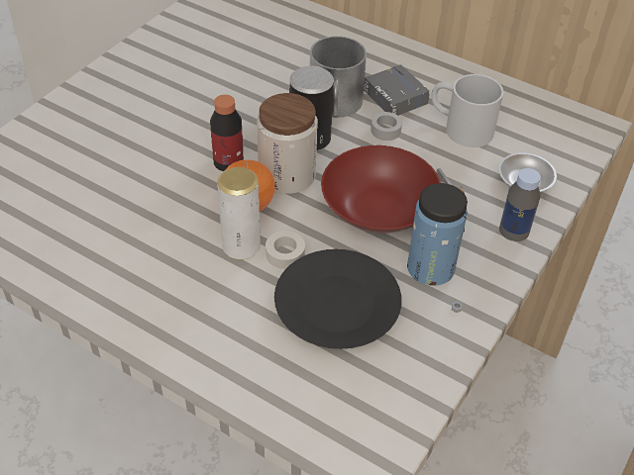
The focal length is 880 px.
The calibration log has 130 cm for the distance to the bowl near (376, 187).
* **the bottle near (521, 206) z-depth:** 119 cm
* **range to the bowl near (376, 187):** 130 cm
